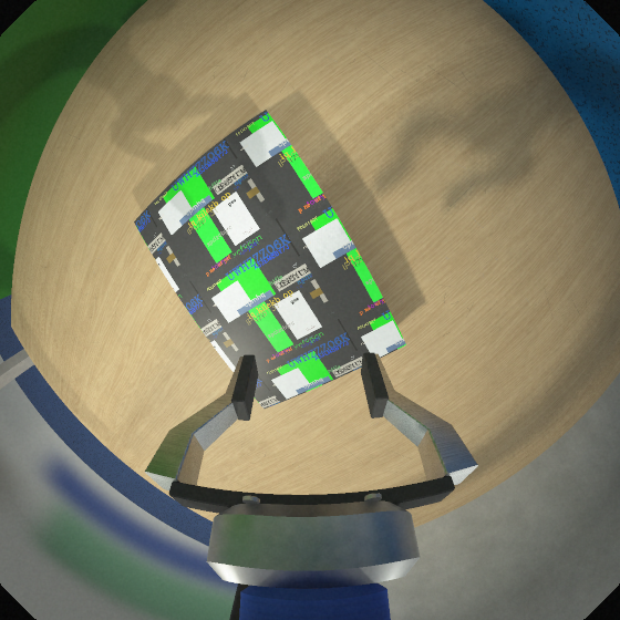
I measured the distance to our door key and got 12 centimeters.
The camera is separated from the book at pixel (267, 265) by 19 centimeters.
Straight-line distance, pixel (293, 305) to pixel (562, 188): 32 centimeters.
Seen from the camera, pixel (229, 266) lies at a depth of 19 centimeters.
